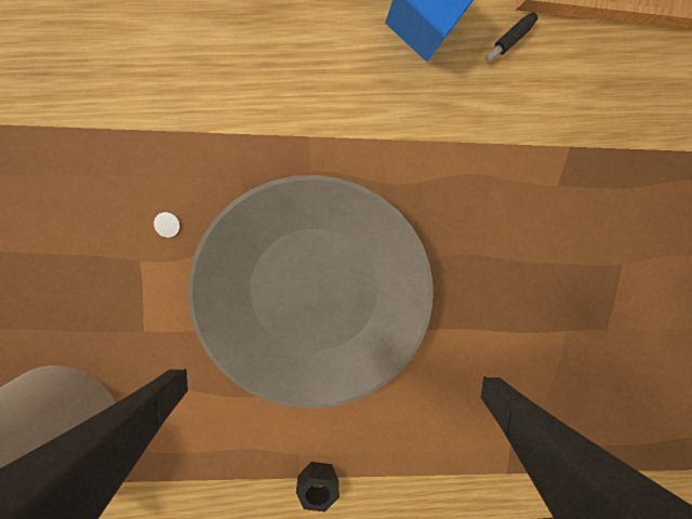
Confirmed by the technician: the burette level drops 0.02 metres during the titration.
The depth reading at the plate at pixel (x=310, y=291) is 0.246 metres.
